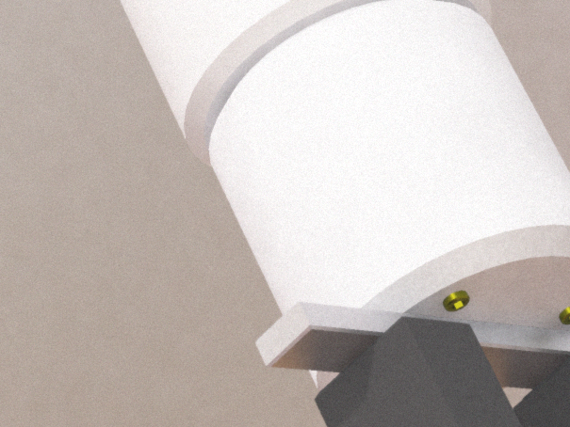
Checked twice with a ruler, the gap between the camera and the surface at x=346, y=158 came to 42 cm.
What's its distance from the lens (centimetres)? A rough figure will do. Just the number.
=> 42
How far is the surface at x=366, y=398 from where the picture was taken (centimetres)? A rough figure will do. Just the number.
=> 40
